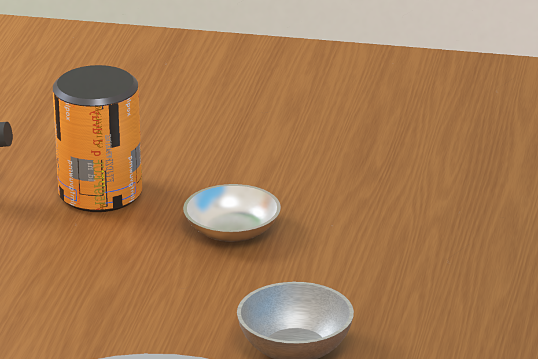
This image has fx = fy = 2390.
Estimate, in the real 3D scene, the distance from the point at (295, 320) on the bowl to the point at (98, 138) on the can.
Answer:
Around 0.26 m, point to point.
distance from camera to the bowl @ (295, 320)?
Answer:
Approximately 1.9 m.
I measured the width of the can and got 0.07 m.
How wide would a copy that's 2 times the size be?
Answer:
That comes to 0.14 m.
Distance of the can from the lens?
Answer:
1.96 m from the camera.
